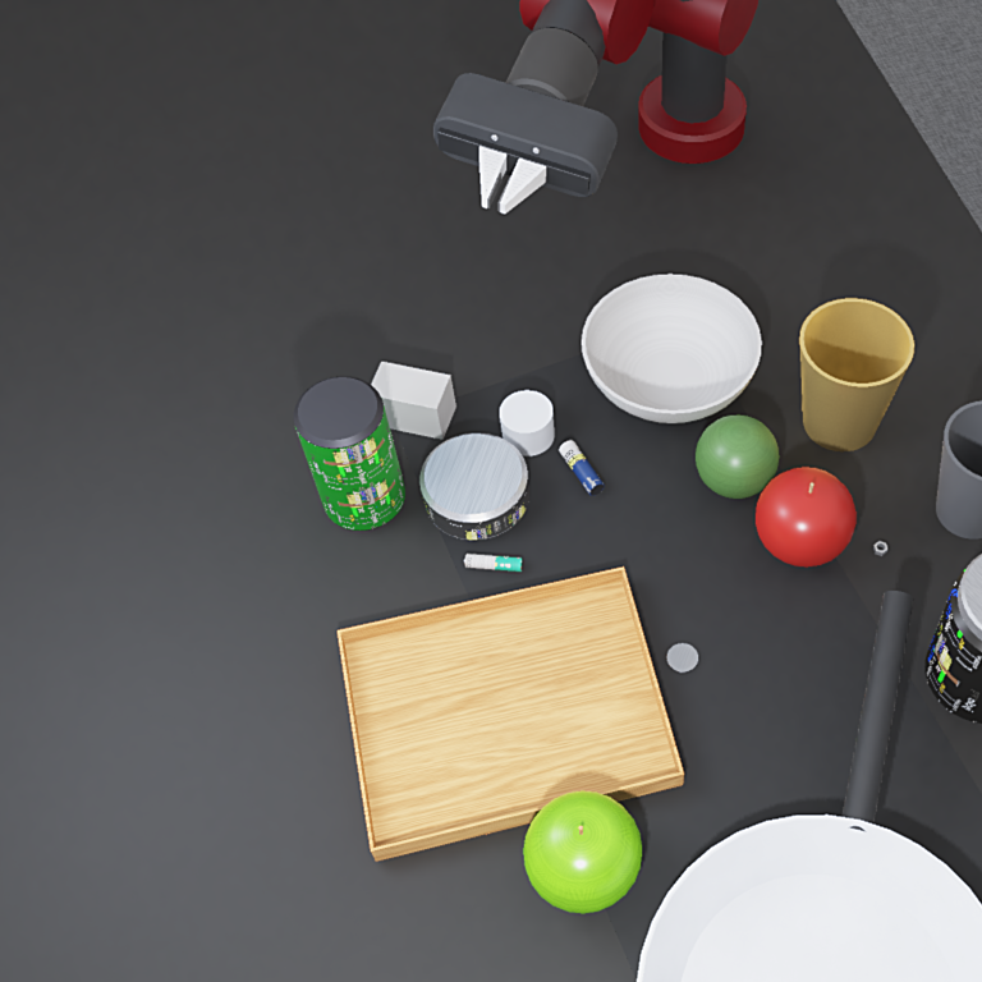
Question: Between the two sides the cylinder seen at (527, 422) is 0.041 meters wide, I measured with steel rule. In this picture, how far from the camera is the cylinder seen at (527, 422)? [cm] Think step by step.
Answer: Physical size: about 4.1 cm (from the question)
Edges: (502, 425), (553, 421)
Size in the image = sqrt((553 - 502)^2 + (425 - 421)^2) = 51 px
Focal length: about 1350 px
Depth = focal length * physical size / size in the image = 1350 * 4.1 / 51 = 108.5 cm
